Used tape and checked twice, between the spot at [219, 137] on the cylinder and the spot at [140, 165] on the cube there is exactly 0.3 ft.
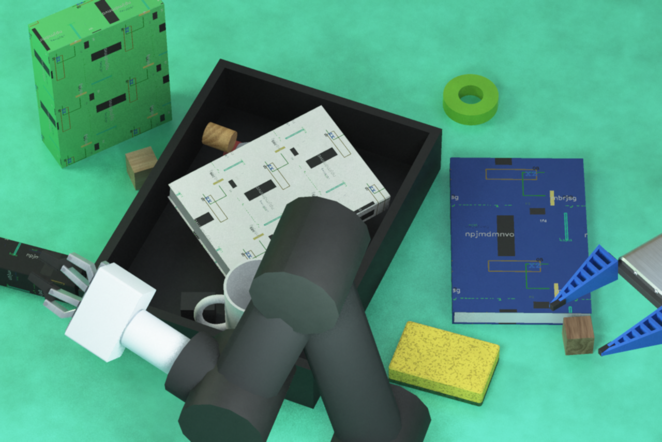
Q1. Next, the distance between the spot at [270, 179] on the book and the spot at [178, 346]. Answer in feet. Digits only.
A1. 1.3

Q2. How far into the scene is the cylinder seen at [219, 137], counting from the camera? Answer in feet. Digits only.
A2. 10.1

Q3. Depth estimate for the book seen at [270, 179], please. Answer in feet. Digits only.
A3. 10

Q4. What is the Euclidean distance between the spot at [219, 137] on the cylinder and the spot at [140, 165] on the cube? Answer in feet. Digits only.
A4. 0.3

